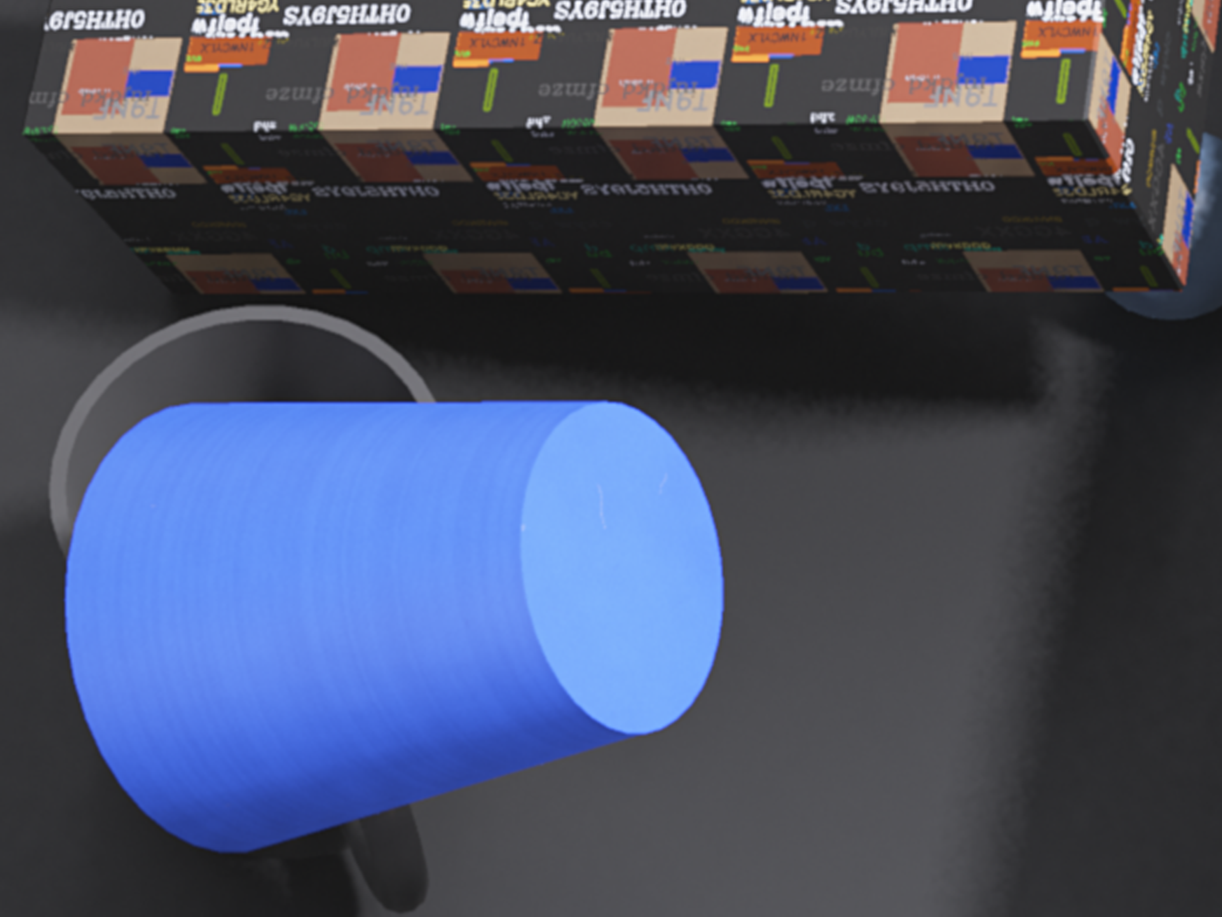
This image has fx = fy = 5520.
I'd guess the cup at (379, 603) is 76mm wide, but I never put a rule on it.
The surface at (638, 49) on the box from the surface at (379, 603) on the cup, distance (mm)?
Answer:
Approximately 172mm.
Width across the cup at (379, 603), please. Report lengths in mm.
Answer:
Approximately 70mm.
